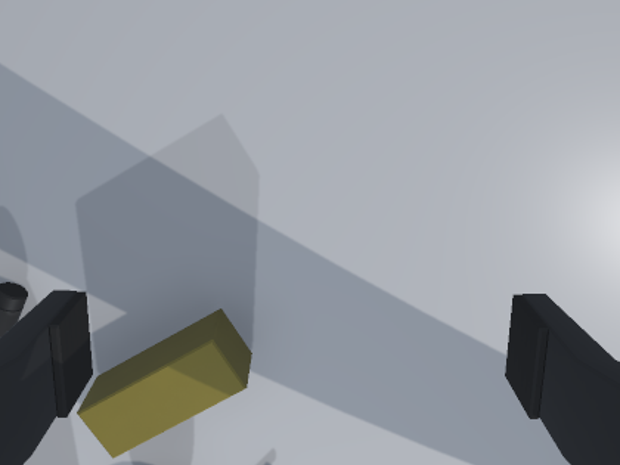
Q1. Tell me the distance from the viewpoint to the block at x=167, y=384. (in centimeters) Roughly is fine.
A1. Somewhere near 36 cm.

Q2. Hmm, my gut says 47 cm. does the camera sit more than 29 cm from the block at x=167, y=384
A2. Yes.

